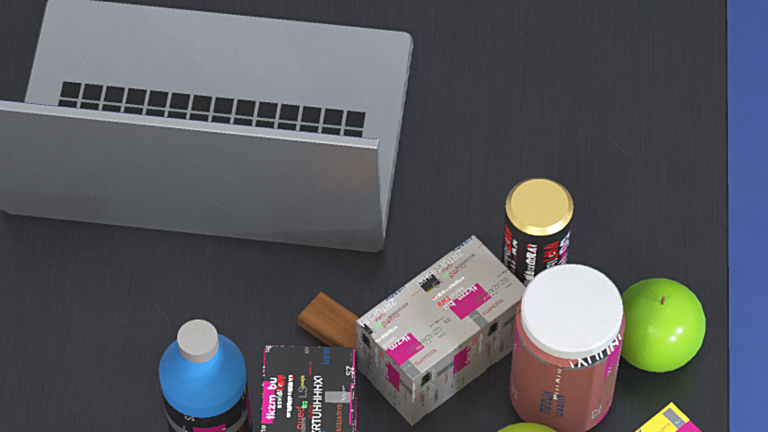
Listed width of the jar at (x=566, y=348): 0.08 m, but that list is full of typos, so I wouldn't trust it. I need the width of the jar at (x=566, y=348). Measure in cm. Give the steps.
Depth ≈ 187.4 cm
Endpoints: (514, 340), (618, 358)
Apparent span = √((618 - 514)² + (358 - 340)²) = 106 px
Focal length ≈ 2440 px
True span = depth · apparent span / focal length = 187.4 · 106 / 2440 = 8.1 cm
